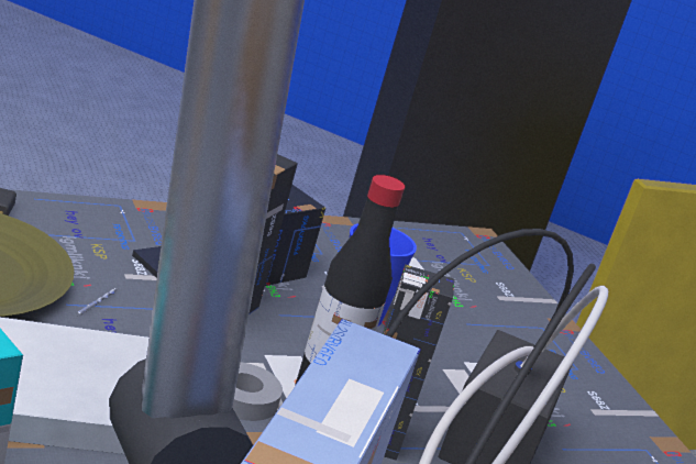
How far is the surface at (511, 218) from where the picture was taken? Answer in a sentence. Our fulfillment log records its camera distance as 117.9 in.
The surface at (511, 218) sits 117.9 in from the camera.
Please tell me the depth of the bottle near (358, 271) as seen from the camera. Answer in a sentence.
In camera coordinates, the bottle near (358, 271) has a depth of 53.5 in.
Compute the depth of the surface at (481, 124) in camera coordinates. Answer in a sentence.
The depth of the surface at (481, 124) is 111.7 in.
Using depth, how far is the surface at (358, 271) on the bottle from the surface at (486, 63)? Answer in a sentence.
The segment joining the surface at (358, 271) on the bottle and the surface at (486, 63) has a length of 58.7 in.
